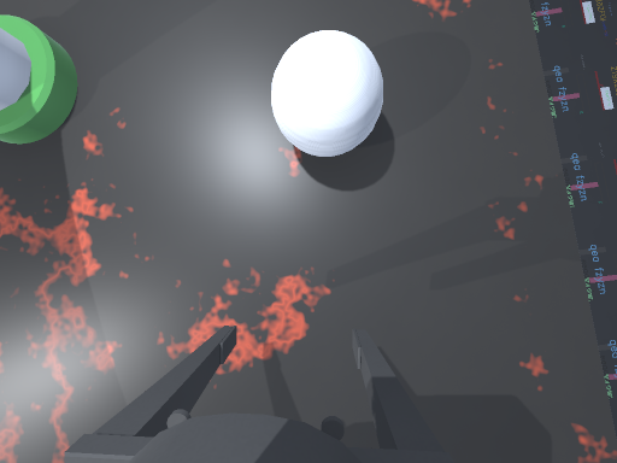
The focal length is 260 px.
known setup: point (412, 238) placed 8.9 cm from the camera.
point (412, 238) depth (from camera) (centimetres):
8.9
